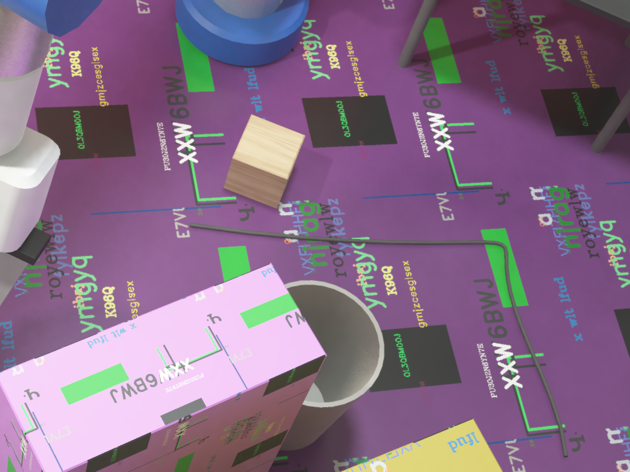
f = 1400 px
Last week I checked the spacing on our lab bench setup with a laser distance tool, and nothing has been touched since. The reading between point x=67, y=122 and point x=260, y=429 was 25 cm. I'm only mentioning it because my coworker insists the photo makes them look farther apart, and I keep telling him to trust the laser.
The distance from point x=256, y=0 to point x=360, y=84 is 8 cm.
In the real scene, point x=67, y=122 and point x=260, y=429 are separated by 25 cm, point to point.
